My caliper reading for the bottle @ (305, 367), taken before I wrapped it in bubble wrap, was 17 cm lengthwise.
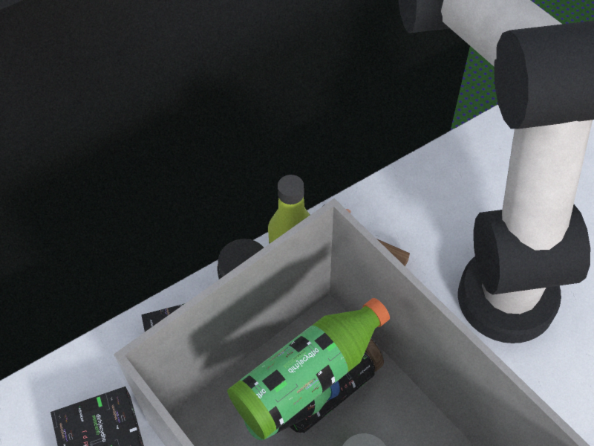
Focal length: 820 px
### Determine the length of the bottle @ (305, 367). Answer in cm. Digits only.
17

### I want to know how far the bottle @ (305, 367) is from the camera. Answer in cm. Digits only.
74

